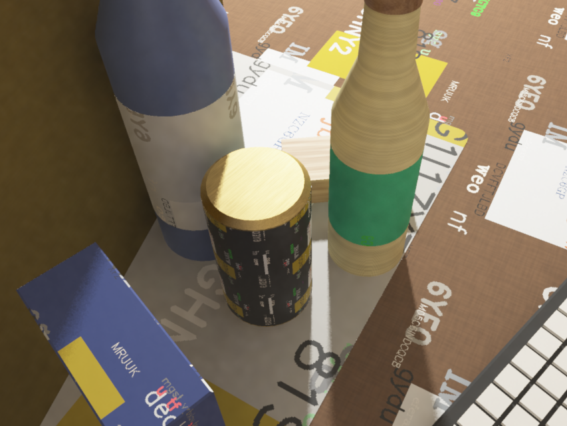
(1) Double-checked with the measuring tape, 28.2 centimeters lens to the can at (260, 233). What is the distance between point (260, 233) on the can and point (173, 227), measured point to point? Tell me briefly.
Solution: 10.6 centimeters
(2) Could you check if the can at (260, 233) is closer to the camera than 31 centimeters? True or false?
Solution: True
